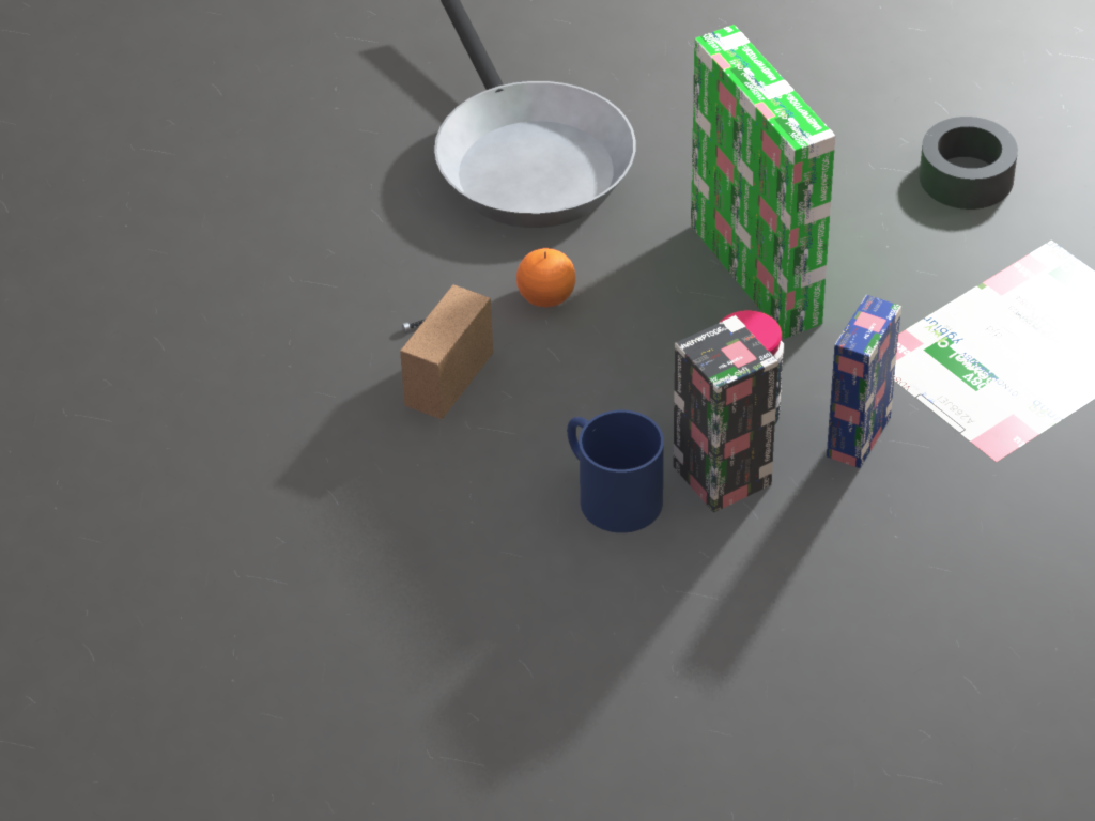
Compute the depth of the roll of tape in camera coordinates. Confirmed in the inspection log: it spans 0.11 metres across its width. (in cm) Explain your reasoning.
True size ≈ 11.0 cm (from the question)
Endpoints: (921, 157), (1015, 168)
Size in pixels = √((1015 − 921)² + (168 − 157)²) = 95 px
Focal length ≈ 2790 px
Depth = focal length × true size / size in pixels = 2790 × 11.0 / 95 = 323.1 cm
